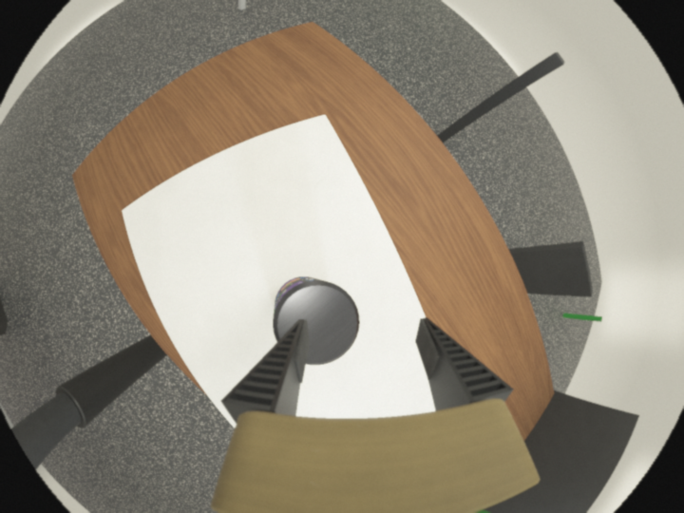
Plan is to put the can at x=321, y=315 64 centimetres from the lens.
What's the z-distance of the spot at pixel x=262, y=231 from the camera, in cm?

27.8 cm

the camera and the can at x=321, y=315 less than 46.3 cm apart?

yes

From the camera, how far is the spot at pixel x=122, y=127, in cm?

21.5 cm

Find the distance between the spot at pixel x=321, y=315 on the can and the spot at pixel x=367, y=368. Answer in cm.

17.5 cm

